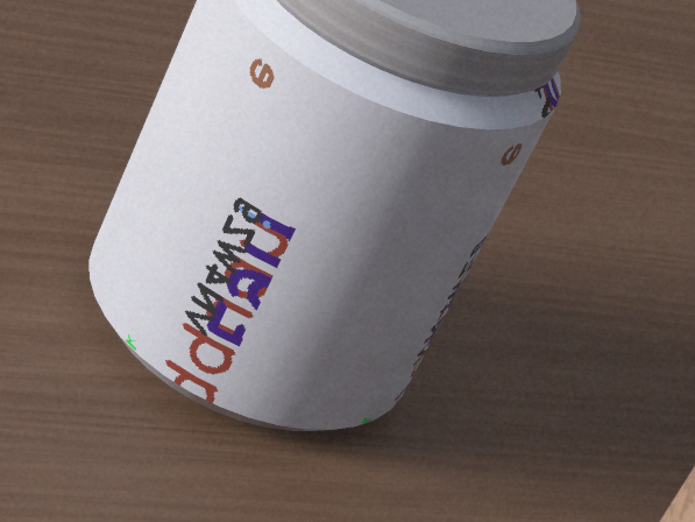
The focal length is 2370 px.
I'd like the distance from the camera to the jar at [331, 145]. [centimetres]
52.8 cm

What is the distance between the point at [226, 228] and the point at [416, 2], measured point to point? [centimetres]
7 cm

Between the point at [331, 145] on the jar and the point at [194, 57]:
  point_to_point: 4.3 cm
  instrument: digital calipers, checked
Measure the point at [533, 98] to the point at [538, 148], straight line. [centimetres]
21.2 cm

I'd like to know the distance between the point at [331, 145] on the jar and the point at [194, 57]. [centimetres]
4.3 cm

